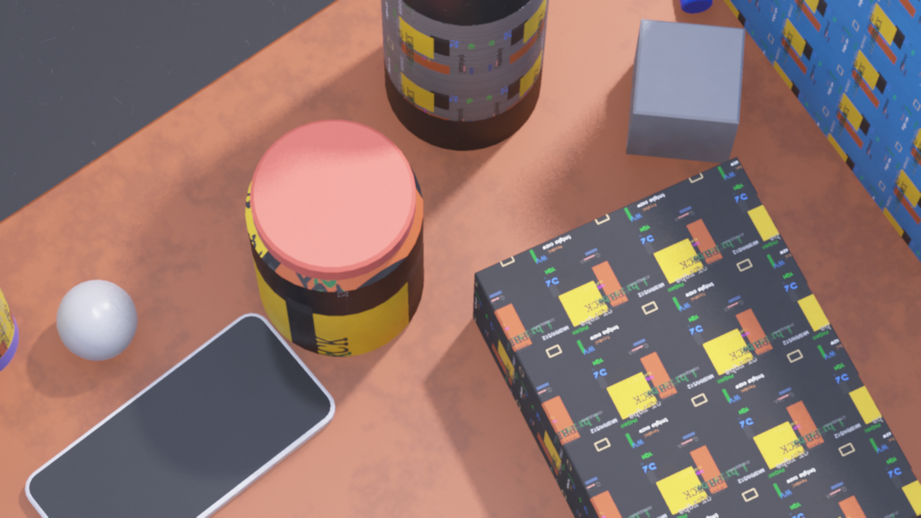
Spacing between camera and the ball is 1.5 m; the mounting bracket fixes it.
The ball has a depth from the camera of 1.5 m.
